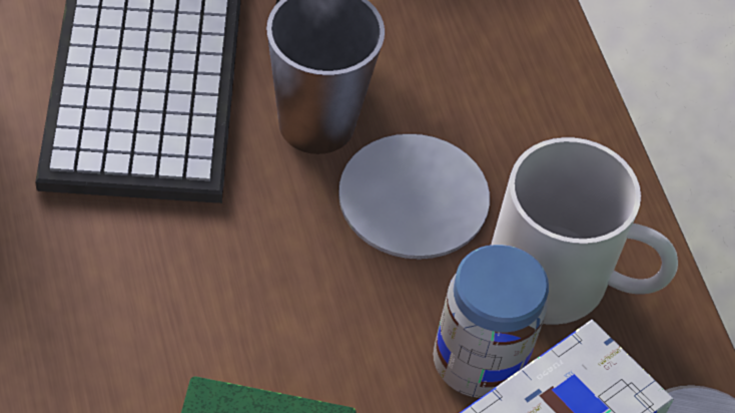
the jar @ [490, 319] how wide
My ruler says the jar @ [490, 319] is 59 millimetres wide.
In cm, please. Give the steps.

Real span: about 5.9 cm, as given
So the width is 5.9 cm.
